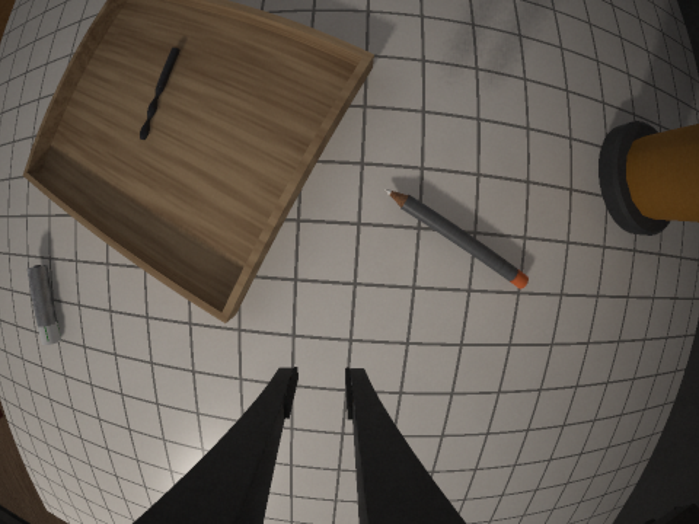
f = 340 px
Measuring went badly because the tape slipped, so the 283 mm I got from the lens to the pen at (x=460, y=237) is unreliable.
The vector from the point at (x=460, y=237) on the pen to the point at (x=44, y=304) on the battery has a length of 335 mm.
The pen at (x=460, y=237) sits 203 mm from the camera.
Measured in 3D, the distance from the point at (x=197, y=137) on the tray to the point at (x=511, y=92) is 220 mm.
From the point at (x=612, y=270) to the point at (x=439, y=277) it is 151 mm.
